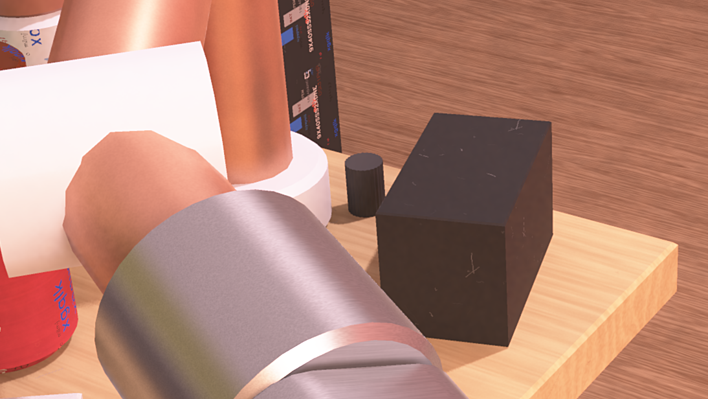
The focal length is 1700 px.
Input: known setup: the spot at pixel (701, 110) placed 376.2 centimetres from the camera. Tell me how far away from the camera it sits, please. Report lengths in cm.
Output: 376.2 centimetres
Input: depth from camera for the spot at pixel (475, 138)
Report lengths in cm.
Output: 106.9 centimetres
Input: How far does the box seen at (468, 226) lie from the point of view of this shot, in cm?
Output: 98.2 centimetres
